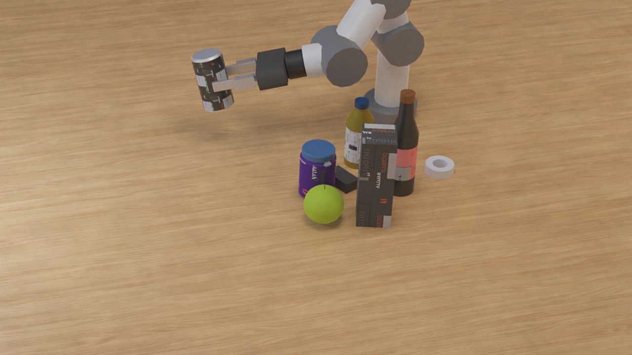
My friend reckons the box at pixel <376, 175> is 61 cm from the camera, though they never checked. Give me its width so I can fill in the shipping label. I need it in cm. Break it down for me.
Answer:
Depth ≈ 287.6 cm
Endpoints: (358, 174), (394, 177)
Apparent size = √((394 − 358)² + (177 − 174)²) = 36 px
Focal length ≈ 1480 px
True size = depth × apparent size / focal length = 287.6 × 36 / 1480 = 7.0 cm
